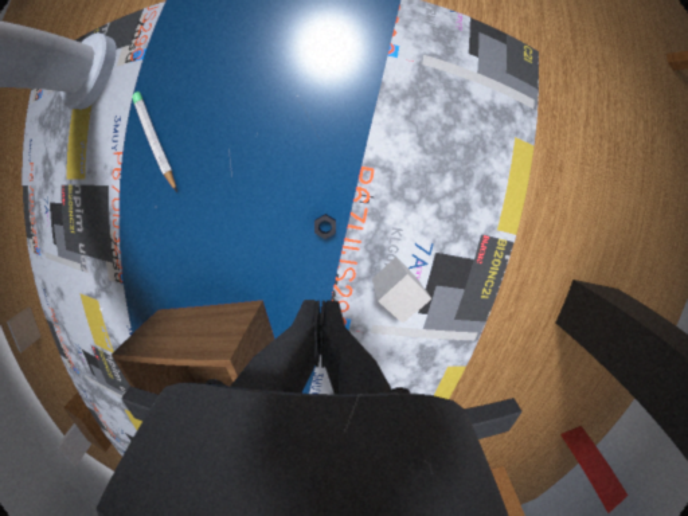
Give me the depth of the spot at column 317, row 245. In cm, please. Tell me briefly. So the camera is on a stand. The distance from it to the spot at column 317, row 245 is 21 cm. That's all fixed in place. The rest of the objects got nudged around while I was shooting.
The spot at column 317, row 245 sits 21 centimetres from the camera.
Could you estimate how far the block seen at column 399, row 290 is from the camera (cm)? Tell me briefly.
The block seen at column 399, row 290 is at a depth of 17.9 centimetres.
